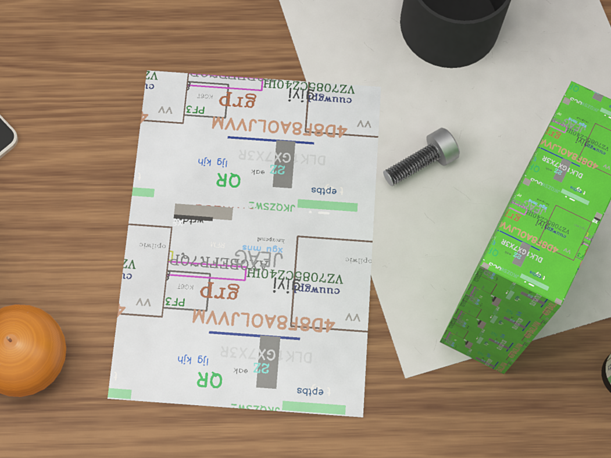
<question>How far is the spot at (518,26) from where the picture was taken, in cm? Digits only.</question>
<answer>113.3</answer>
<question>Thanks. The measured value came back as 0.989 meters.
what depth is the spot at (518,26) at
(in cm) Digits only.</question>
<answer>98.9</answer>
